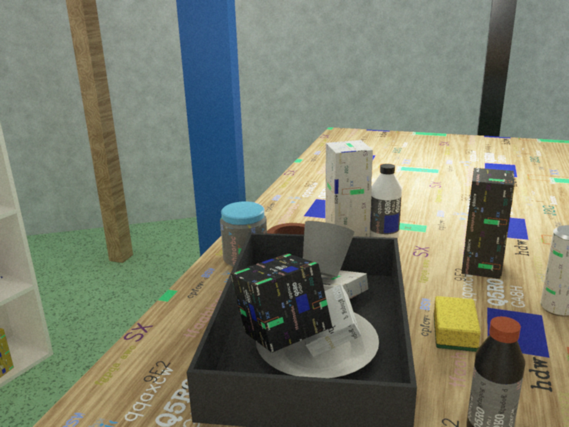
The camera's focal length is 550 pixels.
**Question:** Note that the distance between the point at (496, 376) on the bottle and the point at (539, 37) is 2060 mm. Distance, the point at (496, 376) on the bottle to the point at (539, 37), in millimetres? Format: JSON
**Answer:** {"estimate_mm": 2060}

